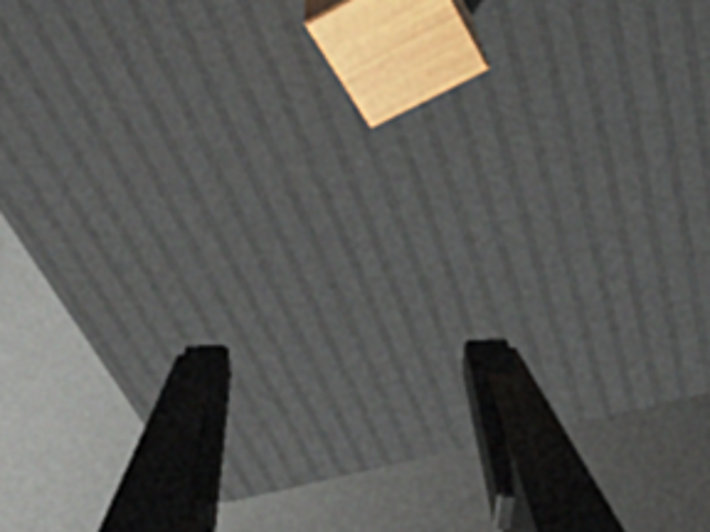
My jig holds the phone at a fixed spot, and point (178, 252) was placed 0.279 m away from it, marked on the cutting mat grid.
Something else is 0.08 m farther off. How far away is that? 0.359 m
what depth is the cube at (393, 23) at 0.199 m
